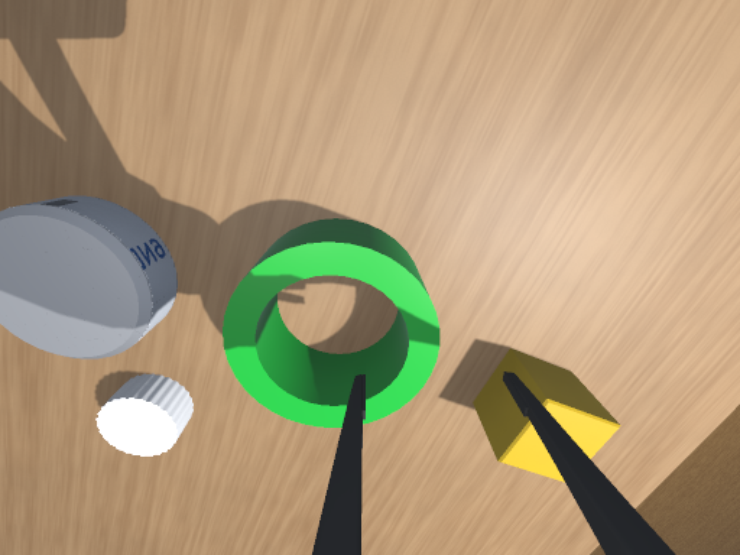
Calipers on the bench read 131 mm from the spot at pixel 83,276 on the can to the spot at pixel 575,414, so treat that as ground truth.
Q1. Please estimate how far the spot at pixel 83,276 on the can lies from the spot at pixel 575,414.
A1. 131 mm.

